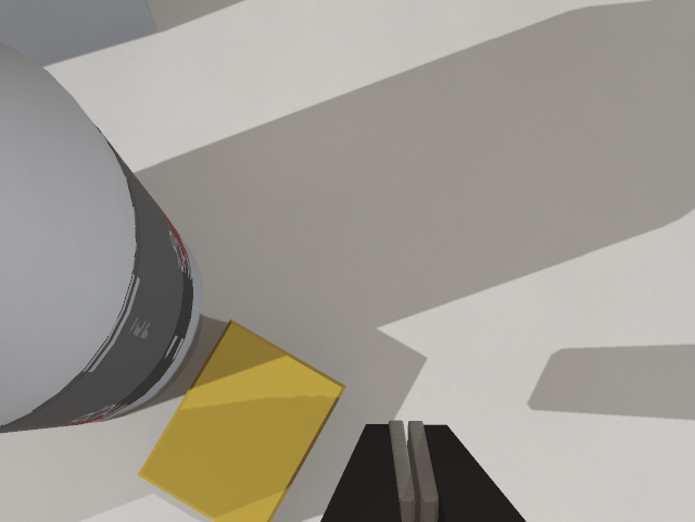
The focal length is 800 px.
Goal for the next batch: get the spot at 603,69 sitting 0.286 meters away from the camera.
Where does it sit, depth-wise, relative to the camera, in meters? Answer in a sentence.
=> The depth of the spot at 603,69 is 0.158 meters.
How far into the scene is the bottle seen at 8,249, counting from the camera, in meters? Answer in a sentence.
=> Along the camera's viewing axis, the bottle seen at 8,249 is 0.065 meters out.
